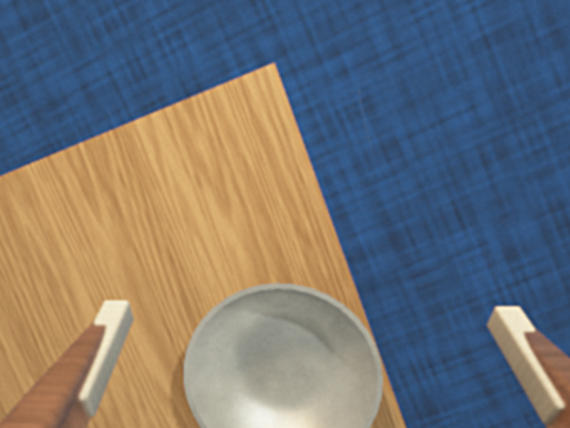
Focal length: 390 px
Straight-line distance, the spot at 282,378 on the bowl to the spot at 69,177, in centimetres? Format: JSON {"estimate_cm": 18.6}
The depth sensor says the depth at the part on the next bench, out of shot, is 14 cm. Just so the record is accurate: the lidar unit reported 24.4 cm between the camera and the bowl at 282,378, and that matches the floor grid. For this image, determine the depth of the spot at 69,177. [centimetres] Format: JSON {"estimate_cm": 24}
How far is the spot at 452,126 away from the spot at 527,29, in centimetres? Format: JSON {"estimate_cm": 6.4}
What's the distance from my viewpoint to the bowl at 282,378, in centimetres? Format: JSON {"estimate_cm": 24.4}
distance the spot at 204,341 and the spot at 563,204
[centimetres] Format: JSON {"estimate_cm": 22.4}
